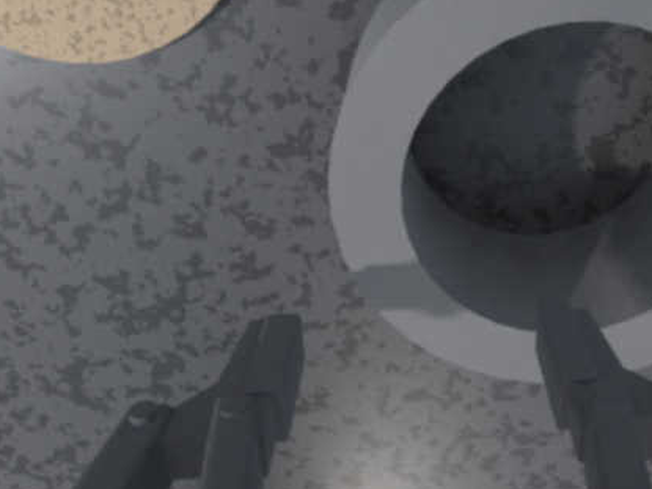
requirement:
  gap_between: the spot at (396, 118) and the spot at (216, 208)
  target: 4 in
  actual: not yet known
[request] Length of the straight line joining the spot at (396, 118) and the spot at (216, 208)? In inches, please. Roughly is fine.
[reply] About 3 in
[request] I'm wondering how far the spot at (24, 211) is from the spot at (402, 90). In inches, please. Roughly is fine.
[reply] About 5 in
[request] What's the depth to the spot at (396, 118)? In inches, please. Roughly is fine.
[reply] About 6 in
